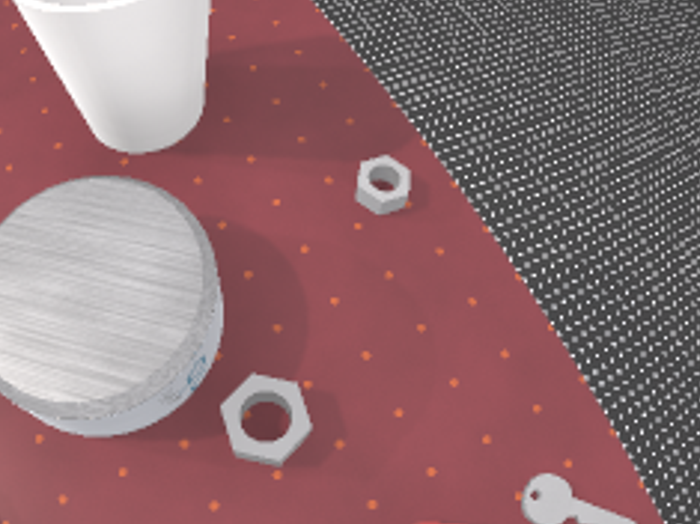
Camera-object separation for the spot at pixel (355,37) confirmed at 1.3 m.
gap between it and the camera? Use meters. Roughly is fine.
Depth: 1.3 m.

